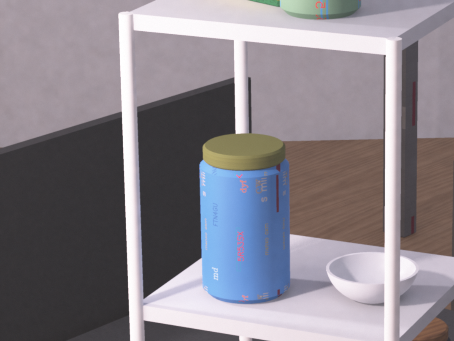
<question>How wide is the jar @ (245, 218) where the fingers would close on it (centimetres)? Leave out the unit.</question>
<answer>9</answer>
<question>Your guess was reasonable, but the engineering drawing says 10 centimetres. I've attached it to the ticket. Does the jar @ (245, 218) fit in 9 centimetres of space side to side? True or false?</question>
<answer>False</answer>
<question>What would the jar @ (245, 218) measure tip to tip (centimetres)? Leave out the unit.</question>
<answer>19</answer>
